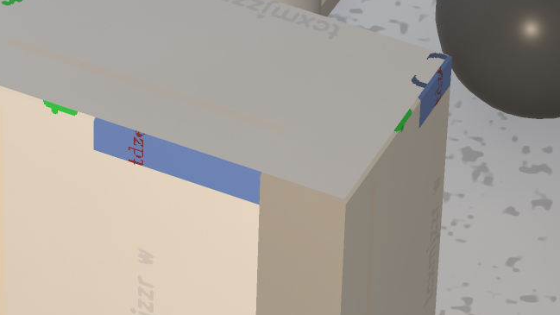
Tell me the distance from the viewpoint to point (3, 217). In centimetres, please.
About 110.4 centimetres.
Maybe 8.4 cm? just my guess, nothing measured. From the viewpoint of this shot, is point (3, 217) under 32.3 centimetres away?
No.
